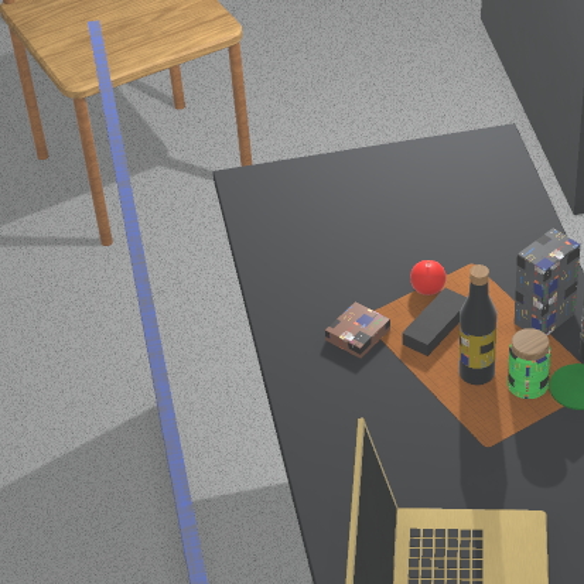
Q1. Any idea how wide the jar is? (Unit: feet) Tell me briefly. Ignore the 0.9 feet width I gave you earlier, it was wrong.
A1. The jar has a width of 0.2 feet.

